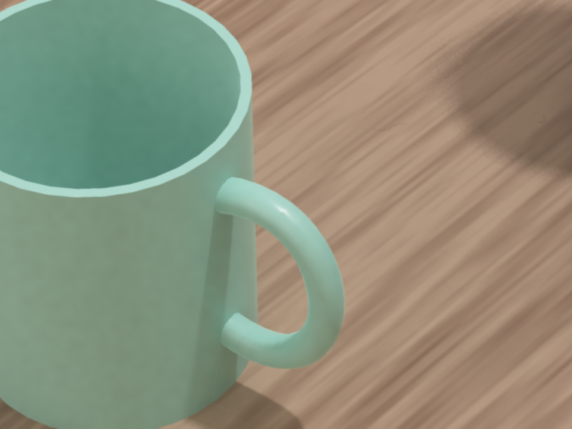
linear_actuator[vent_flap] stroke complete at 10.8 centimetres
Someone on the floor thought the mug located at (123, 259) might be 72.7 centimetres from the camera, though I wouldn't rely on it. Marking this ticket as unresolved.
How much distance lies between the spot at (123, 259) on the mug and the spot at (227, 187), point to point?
About 3.3 centimetres, straight-line.
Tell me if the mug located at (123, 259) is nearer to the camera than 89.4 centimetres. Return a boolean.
true
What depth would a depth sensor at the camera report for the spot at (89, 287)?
64.7 centimetres or so.
